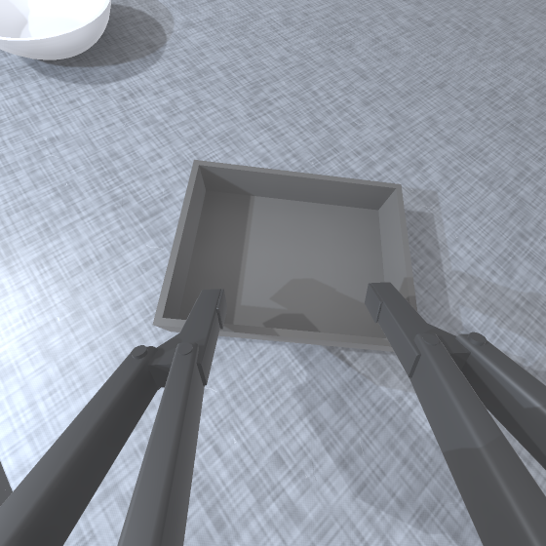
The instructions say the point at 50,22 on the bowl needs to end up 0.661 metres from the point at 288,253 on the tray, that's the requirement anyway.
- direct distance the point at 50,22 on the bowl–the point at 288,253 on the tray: 0.297 metres.
